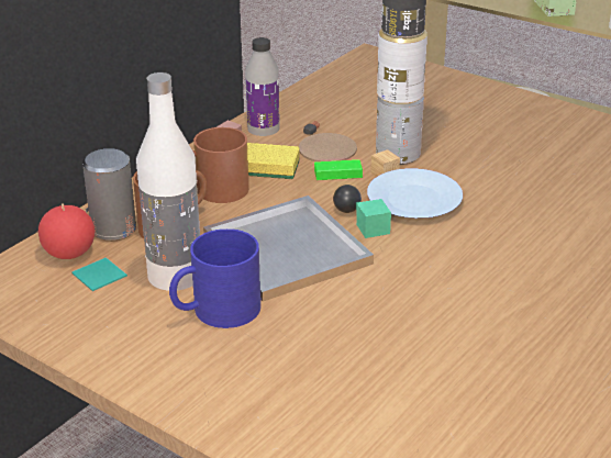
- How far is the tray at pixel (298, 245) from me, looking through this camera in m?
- 1.61 m.
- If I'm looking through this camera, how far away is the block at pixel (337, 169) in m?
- 1.77 m.
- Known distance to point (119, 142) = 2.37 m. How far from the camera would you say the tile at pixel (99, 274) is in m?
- 1.65 m.
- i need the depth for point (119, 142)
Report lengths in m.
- 2.37 m.
